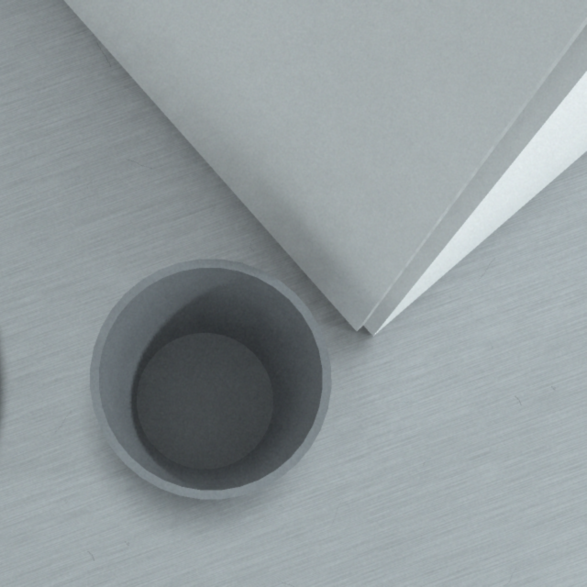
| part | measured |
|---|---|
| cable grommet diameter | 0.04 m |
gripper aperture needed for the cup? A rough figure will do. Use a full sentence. The physical width of the cup comes out to 0.08 m.
